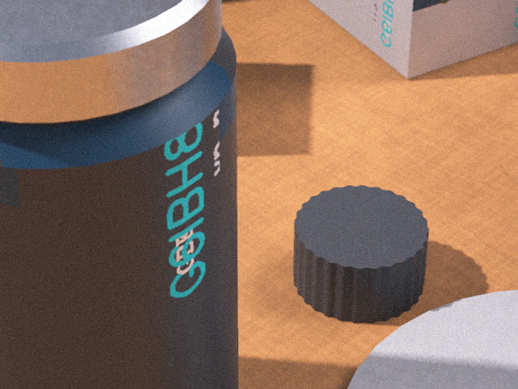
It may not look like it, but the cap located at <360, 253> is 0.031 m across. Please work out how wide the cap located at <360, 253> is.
0.031 m
